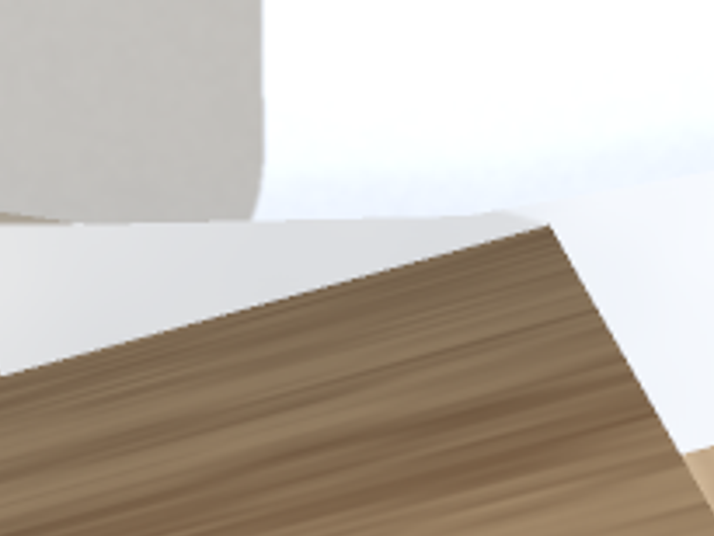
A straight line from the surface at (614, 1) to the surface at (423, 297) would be 0.028 metres long.
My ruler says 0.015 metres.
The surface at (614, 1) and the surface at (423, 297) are 0.015 metres apart.
